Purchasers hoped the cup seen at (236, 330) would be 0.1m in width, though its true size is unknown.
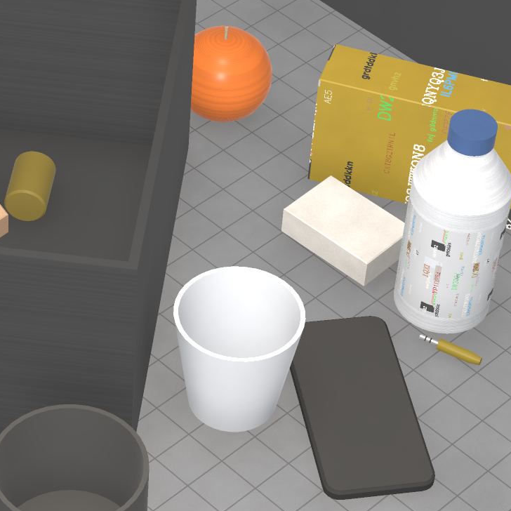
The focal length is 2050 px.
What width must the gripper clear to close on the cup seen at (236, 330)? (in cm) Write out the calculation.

Depth ≈ 125.1 cm
Edge pixels: (181, 358), (299, 337)
Size in the image = sqrt((299 - 181)^2 + (358 - 337)^2) = 120 px
Physical size = depth * size in the image / focal length = 125.1 * 120 / 2050 = 7.3 cm
